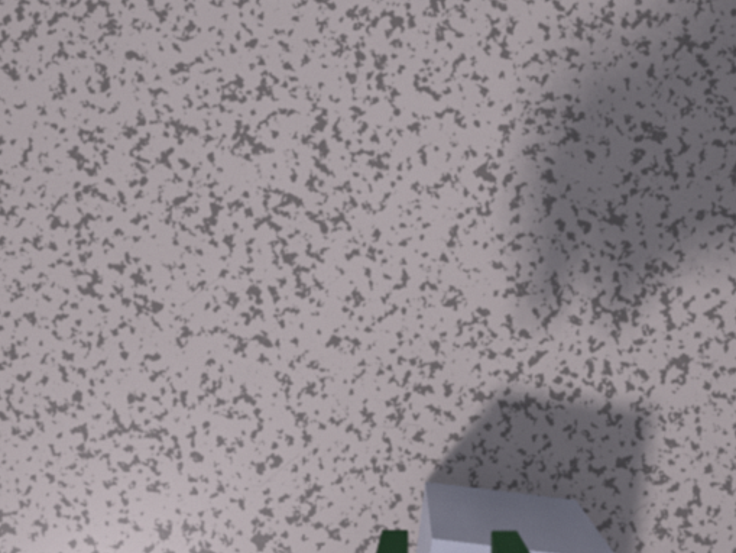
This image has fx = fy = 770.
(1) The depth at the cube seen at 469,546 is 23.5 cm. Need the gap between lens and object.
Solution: 23.5 cm, as you mentioned.
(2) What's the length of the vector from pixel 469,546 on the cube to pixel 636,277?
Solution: 12.1 cm
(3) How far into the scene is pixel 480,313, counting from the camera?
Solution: It's 29 cm away.
